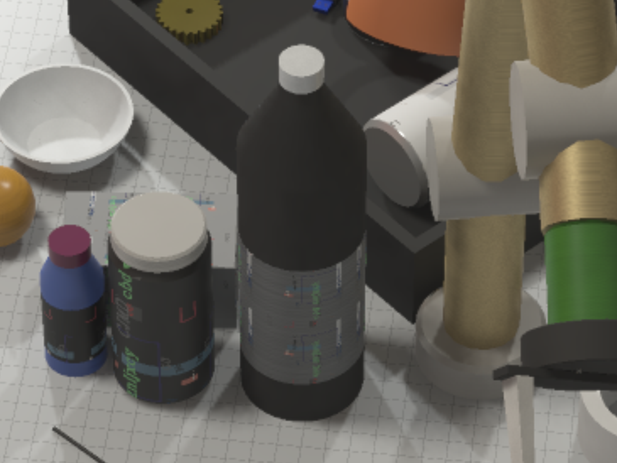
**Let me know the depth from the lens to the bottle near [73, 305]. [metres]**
Approximately 2.86 m

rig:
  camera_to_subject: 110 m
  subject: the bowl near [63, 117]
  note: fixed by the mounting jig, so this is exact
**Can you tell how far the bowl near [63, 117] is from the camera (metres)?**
110 m can't be right. It looks like about 3.09 m.

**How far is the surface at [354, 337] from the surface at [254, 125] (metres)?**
Approximately 0.2 m

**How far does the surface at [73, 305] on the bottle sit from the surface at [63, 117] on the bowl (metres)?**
Approximately 0.27 m

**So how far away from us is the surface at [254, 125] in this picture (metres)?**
Approximately 2.73 m

